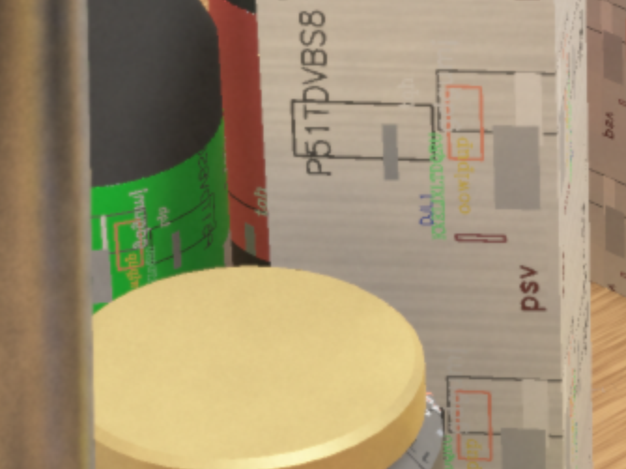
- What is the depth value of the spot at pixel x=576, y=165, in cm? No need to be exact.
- 125 cm
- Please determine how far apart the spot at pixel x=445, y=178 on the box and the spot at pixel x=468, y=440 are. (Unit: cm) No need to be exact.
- 7 cm
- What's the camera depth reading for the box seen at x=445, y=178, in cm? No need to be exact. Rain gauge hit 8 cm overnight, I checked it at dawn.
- 121 cm
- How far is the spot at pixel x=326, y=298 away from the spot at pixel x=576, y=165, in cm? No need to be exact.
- 10 cm
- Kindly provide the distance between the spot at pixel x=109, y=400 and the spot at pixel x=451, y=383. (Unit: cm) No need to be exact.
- 13 cm
